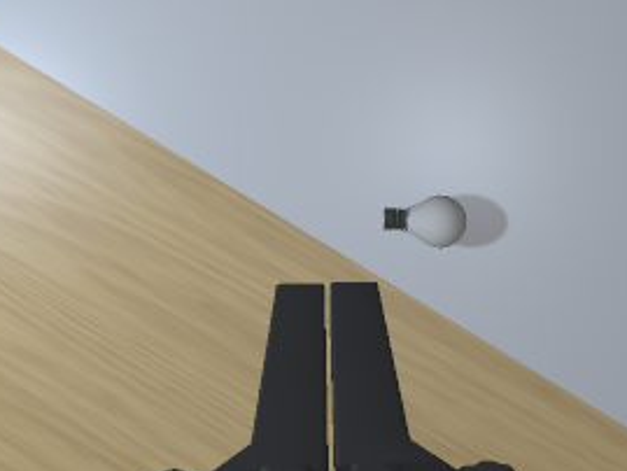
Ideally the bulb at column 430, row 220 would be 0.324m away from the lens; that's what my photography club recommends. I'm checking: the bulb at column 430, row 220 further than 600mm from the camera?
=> No.
